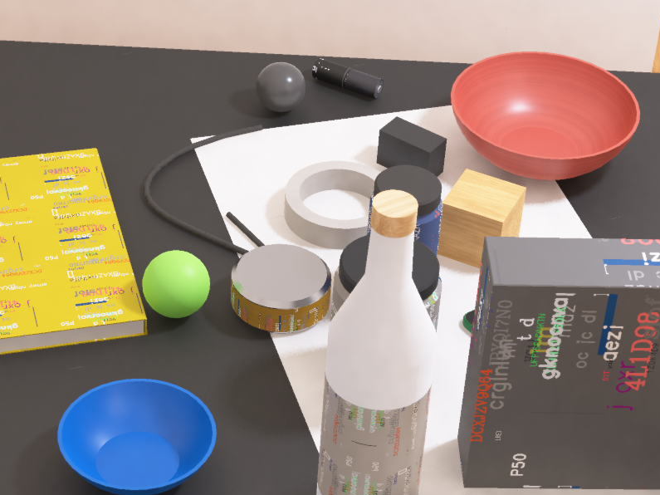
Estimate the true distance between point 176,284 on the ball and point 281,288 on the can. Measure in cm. Roughly 9 cm
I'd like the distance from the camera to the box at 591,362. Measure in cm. Roughly 138 cm
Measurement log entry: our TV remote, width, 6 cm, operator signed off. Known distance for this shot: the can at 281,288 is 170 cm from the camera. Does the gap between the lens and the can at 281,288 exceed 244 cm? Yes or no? No
